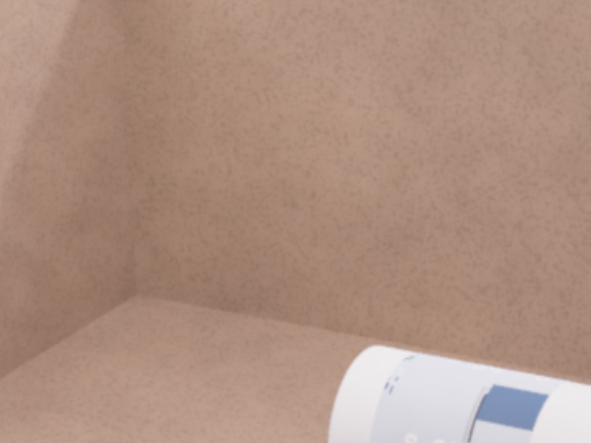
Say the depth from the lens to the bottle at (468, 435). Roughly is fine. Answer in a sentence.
Relative to the camera, the bottle at (468, 435) sits at a depth of 0.81 meters.
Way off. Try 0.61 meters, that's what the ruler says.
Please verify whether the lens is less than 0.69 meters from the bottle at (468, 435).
Yes.
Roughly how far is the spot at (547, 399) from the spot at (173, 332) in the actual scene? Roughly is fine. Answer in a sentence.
Between the spot at (547, 399) and the spot at (173, 332), the distance is 0.18 meters.
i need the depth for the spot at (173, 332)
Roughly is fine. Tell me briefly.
The depth of the spot at (173, 332) is 0.76 meters.
